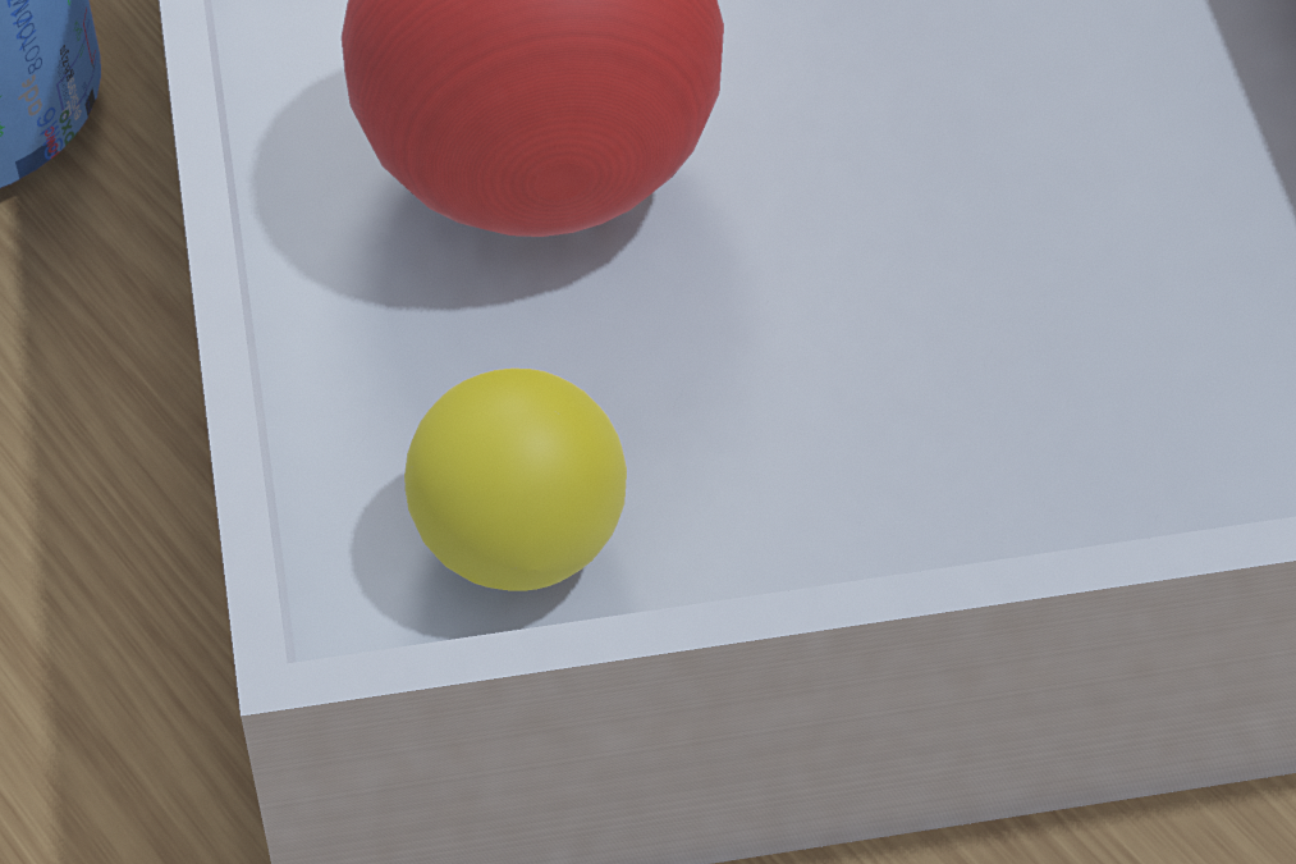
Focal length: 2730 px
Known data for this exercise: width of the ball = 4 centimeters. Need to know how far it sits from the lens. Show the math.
Real size = 4.0 cm, as given
Endpoints: (404, 480), (626, 480)
Size in pixels = 626 - 404 = 222 px
Distance from the camera = focal length · real size / size in pixels = 2730 · 4.0 / 222 = 49.2 cm
